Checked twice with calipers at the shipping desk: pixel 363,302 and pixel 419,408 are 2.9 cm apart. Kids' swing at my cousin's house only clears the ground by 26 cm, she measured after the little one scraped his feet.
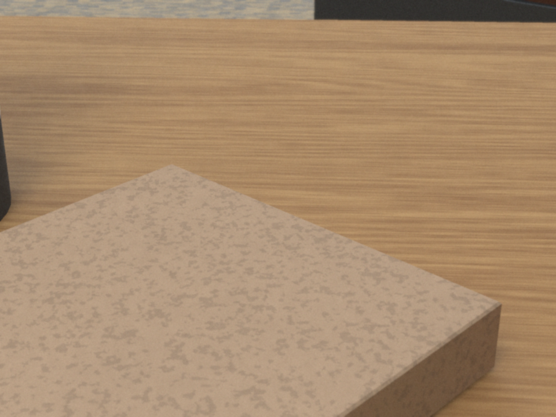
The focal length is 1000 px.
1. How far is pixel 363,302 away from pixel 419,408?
2.9 cm
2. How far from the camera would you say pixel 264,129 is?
39.5 cm
